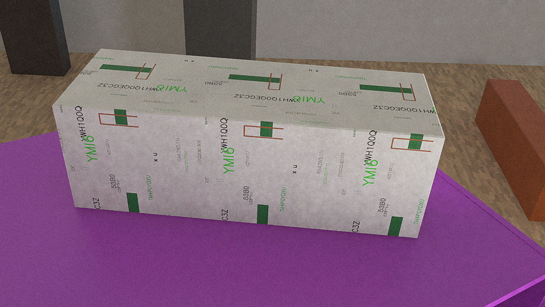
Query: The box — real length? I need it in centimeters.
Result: approx. 20.9 cm
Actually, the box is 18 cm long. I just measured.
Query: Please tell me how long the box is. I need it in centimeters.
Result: 18 cm
